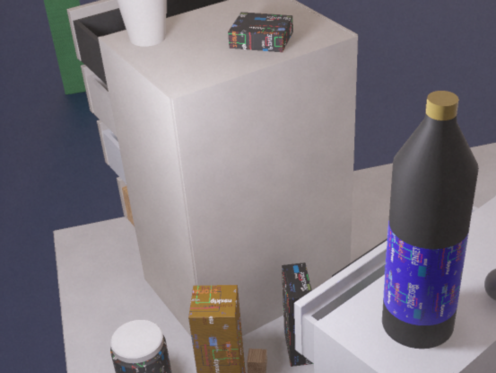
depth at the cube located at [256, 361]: 128.8cm
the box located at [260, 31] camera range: 112.2cm
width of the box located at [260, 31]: 9.2cm
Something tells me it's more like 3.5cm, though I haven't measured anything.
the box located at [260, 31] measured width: 9.2cm
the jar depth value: 116.5cm
